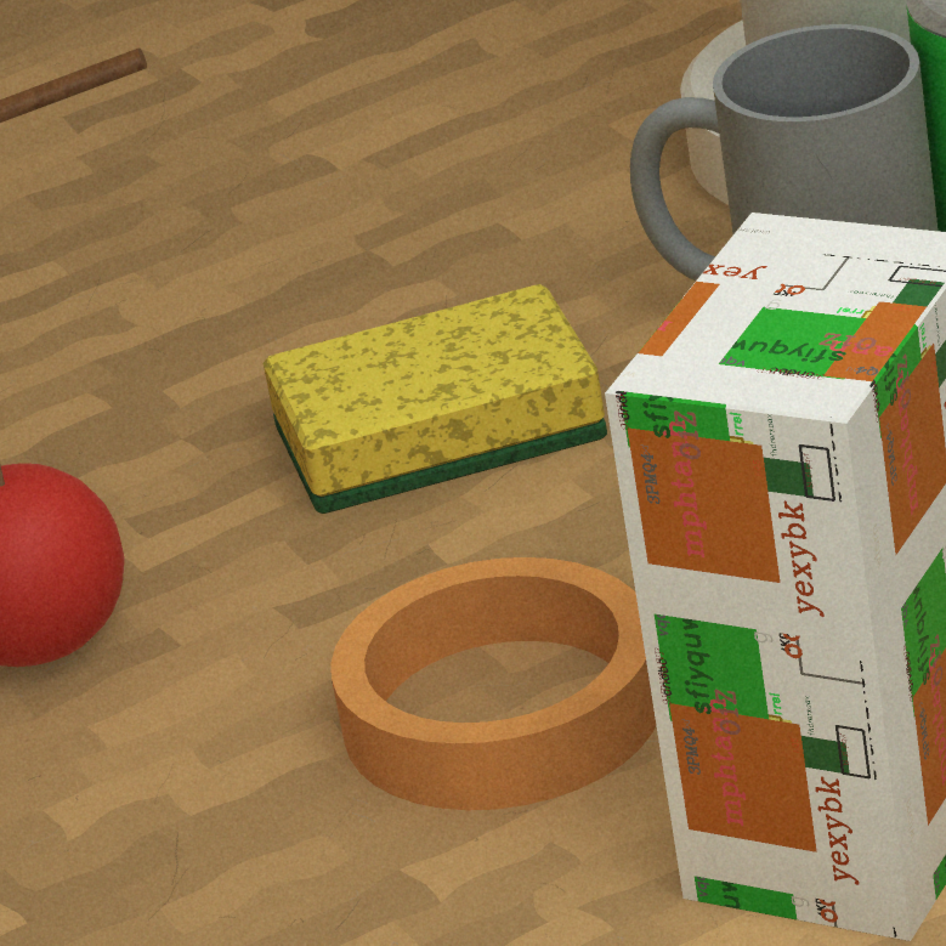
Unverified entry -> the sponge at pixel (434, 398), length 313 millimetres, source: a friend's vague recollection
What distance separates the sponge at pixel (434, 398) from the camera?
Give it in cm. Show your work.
True size ≈ 10.3 cm
Opposite edges: (281, 438), (589, 356)
Size in the image = sqrt((589 - 281)^2 + (438 - 356)^2) = 319 px
Focal length ≈ 4550 px
Distance = focal length * true size / size in the image = 4550 * 10.3 / 319 = 146.9 cm
